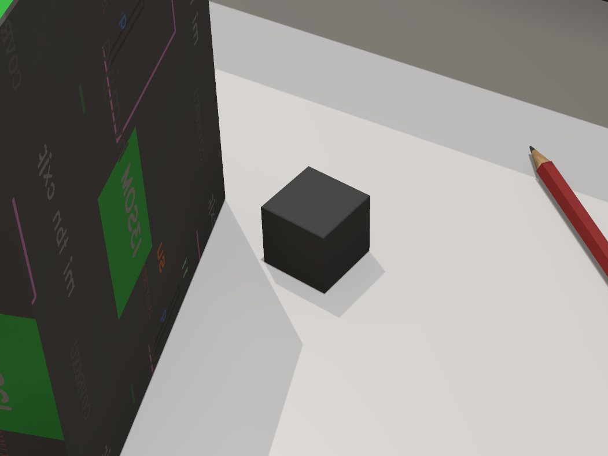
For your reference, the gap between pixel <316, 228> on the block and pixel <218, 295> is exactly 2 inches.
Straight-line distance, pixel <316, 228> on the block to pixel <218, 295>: 2 inches.
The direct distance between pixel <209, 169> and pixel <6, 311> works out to 6.9 inches.
